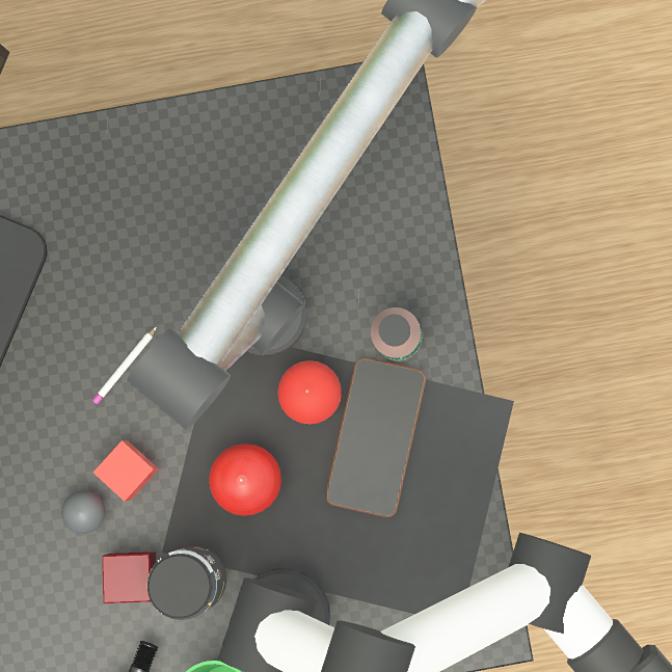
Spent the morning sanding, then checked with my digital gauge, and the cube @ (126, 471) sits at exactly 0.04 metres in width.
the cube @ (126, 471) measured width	0.04 metres
